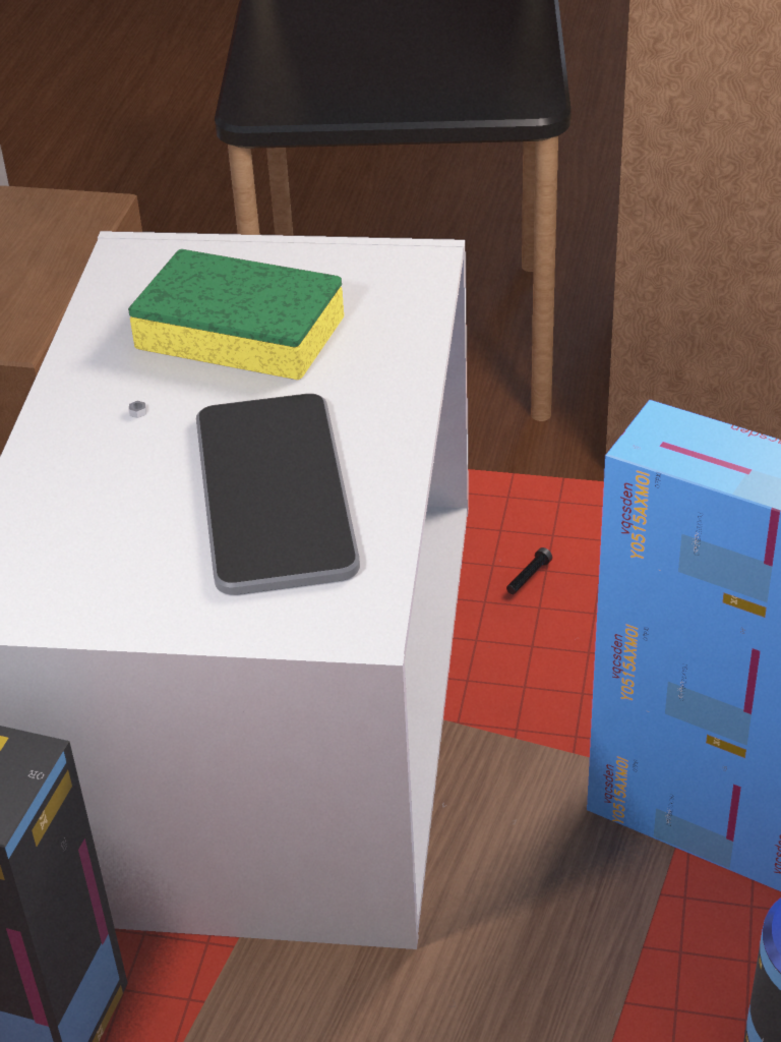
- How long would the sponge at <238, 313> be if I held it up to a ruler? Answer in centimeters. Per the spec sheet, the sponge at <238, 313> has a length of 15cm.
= 15
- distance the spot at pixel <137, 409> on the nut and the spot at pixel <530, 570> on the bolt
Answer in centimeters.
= 43.1
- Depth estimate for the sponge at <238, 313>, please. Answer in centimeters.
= 128
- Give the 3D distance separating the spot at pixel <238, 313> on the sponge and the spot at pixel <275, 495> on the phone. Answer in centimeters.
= 18.4
